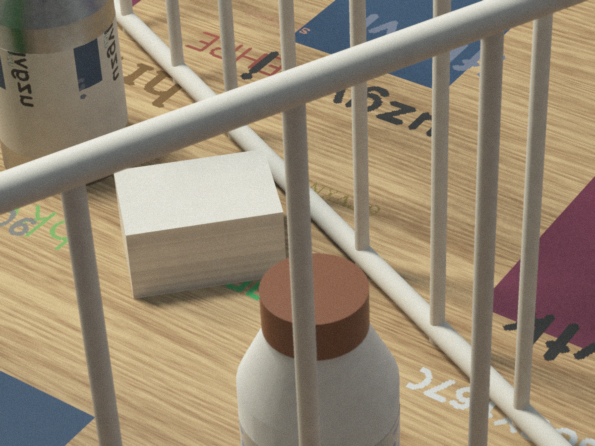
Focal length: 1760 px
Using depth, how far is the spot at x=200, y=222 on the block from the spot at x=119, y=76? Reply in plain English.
It comes to 8.9 centimeters.
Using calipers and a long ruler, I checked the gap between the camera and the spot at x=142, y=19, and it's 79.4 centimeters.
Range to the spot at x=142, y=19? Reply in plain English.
That's 79.4 centimeters.
